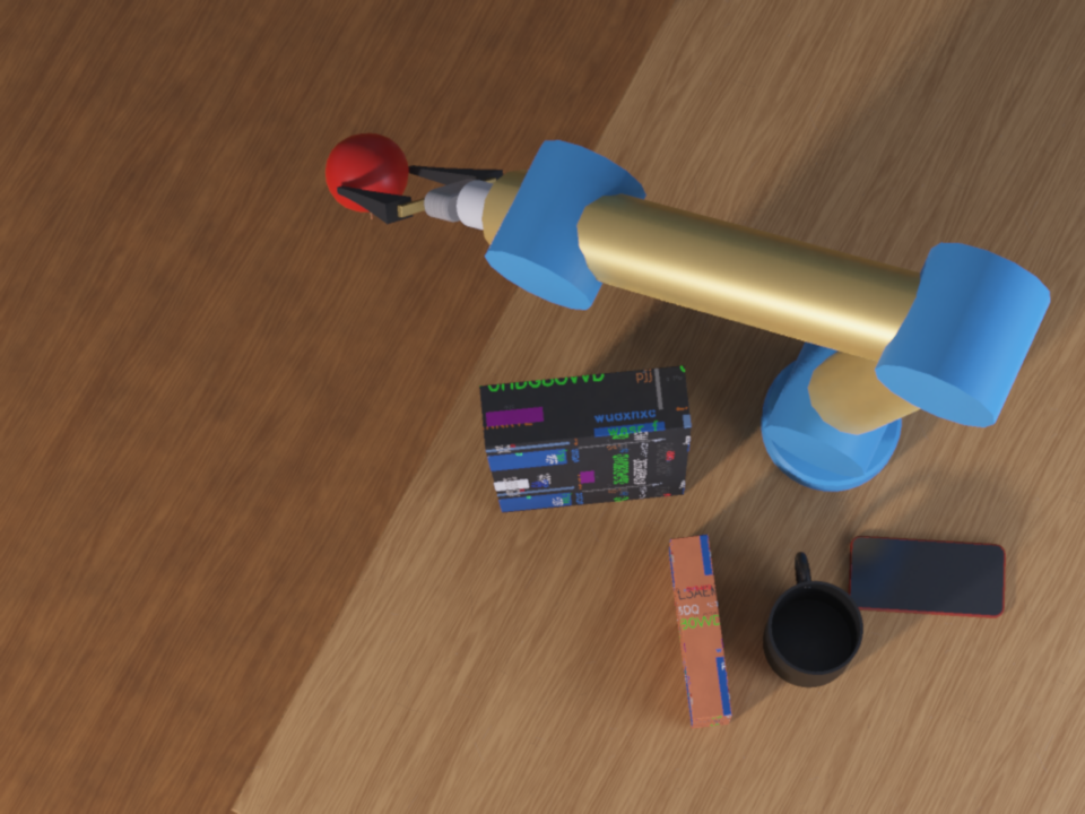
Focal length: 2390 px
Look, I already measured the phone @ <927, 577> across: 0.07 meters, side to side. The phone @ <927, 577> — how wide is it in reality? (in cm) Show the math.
Real size ≈ 7.0 cm (as stated)
No estimate is needed, so the answer is 7.0 cm.
